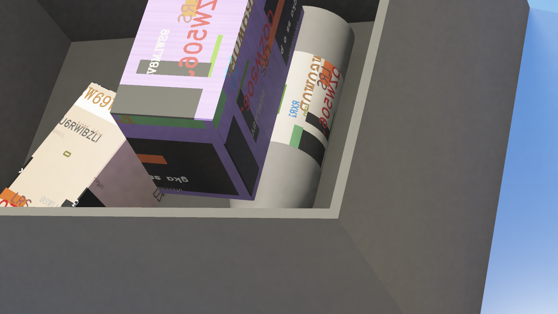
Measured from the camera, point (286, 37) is 817 mm away.
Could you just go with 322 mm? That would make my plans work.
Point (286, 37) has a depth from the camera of 817 mm.
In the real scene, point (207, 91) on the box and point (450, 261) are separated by 173 mm, point to point.
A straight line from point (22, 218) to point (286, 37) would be 261 mm long.
